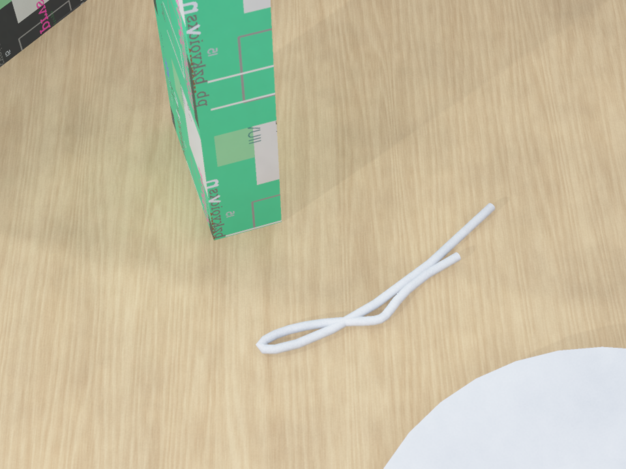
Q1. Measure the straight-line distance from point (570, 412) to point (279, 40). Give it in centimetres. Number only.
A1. 28.3

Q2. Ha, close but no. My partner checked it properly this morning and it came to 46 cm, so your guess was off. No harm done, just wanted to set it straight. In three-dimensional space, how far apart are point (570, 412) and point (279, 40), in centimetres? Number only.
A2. 46

